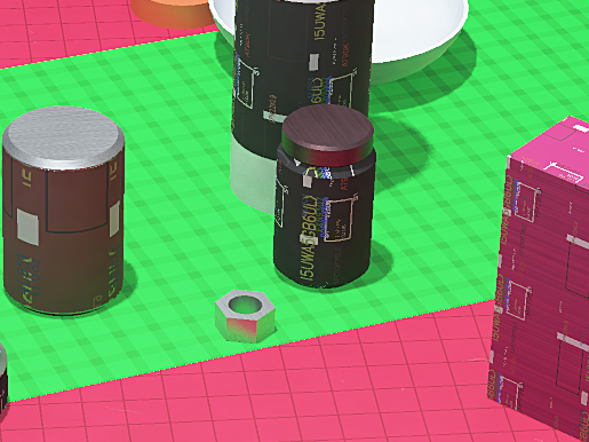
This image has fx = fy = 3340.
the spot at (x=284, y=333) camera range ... 2.03m
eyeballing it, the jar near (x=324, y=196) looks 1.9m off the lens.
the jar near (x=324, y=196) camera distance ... 2.03m
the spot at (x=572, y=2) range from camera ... 2.41m
